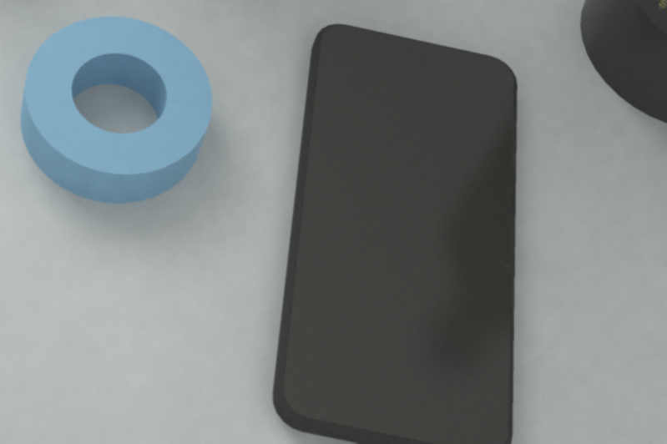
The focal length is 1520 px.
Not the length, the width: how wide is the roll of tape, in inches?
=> 2.4
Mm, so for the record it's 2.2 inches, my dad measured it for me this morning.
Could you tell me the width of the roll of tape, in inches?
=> 2.2
